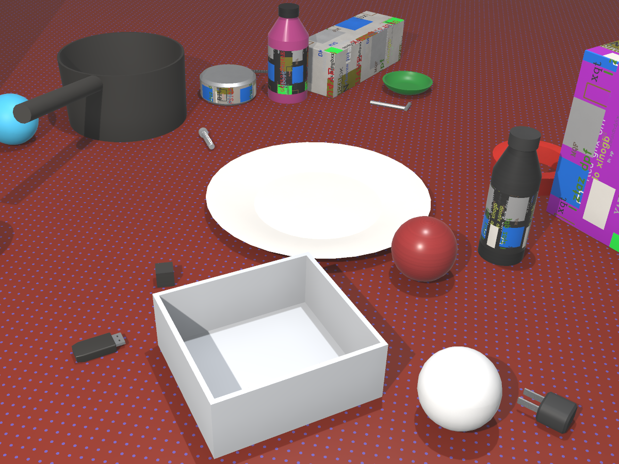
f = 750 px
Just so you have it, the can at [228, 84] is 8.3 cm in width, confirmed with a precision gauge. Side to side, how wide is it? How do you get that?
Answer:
True span ≈ 8.3 cm, as given
Answer: 8.3 cm
